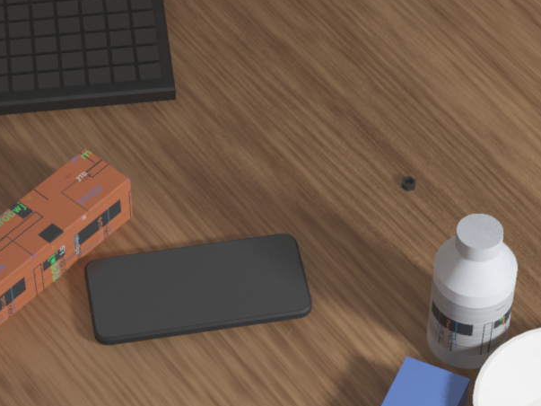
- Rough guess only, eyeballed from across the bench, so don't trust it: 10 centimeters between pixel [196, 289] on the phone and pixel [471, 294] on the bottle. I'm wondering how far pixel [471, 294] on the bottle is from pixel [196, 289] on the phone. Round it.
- ~20 centimeters
